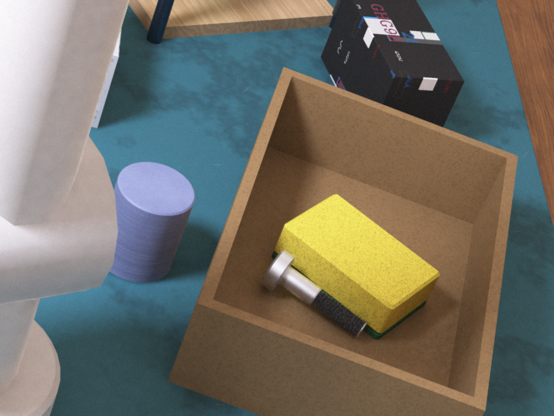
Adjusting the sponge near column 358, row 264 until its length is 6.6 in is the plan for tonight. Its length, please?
4.5 in
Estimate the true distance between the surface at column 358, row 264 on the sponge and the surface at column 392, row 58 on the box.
9.1 in
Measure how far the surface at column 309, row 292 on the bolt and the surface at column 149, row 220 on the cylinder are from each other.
5.3 in
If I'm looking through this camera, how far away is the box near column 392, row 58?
53 in
